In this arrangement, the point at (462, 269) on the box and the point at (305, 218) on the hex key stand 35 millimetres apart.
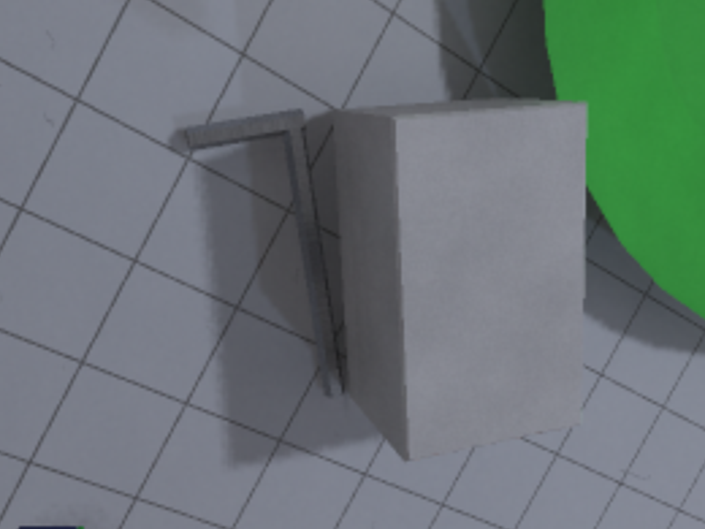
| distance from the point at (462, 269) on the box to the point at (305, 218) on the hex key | 35 millimetres. |
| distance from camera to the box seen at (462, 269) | 132 millimetres. |
